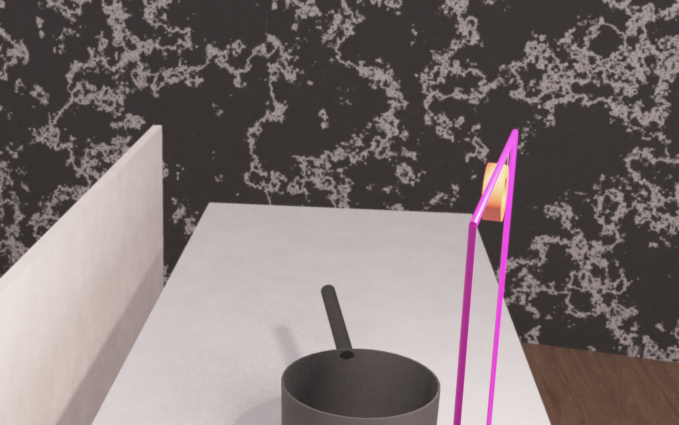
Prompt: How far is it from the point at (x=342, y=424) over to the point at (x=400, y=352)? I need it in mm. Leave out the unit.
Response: 469

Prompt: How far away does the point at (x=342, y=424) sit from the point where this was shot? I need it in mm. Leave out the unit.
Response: 1176

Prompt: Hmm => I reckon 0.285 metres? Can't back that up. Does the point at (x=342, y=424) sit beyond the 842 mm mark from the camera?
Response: yes

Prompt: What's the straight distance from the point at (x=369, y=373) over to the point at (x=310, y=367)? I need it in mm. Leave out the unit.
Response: 85

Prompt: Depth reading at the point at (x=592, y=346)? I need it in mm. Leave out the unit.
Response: 3862

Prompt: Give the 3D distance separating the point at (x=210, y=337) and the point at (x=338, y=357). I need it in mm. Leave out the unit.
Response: 372

